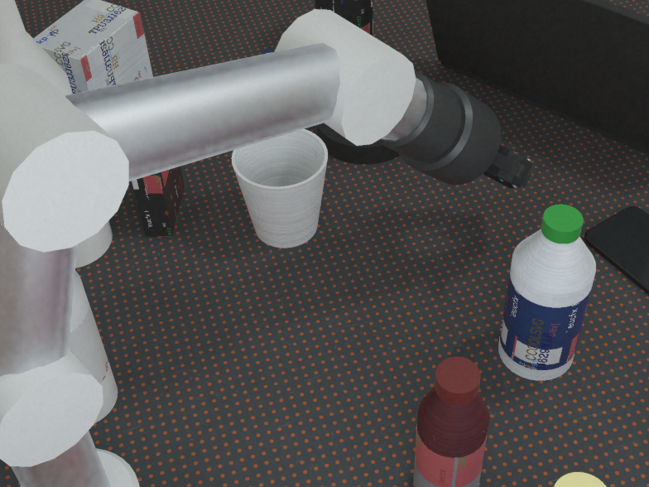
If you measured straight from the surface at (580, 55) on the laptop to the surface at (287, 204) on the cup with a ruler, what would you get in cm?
33.4 centimetres
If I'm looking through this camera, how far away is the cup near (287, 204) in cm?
87 centimetres
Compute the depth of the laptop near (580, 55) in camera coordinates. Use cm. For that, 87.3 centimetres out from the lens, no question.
87.3 centimetres
